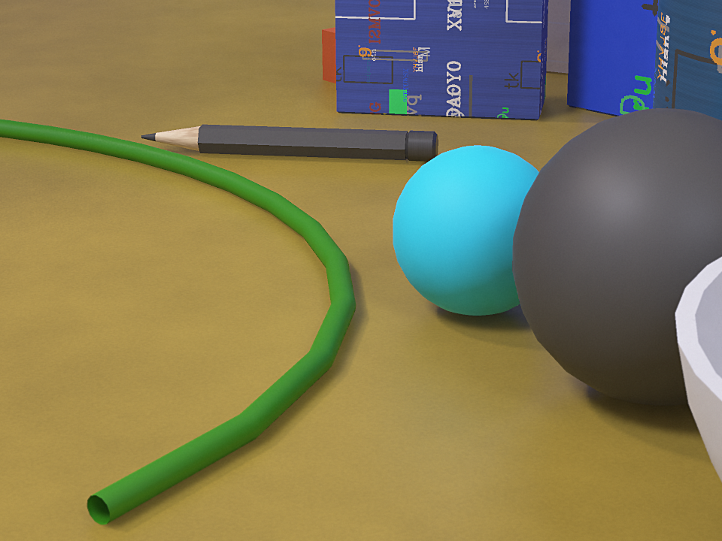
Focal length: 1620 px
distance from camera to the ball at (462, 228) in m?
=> 0.36 meters
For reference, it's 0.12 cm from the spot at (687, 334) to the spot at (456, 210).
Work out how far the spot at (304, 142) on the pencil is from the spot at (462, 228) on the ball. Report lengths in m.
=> 0.152 meters
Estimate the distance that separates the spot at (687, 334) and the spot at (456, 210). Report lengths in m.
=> 0.12 cm can't be right. It looks like about 0.121 meters.
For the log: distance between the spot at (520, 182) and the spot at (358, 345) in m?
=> 0.052 meters
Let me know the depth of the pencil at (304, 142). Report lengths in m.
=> 0.503 meters
